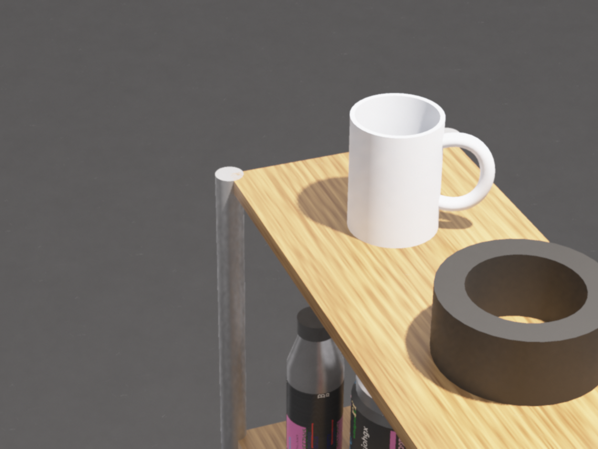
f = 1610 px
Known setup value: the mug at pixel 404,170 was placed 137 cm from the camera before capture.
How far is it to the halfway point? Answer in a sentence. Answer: That would be 68.5 cm.
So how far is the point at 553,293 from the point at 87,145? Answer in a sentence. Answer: A string stretched from the point at 553,293 to the point at 87,145 would measure 232.7 cm.
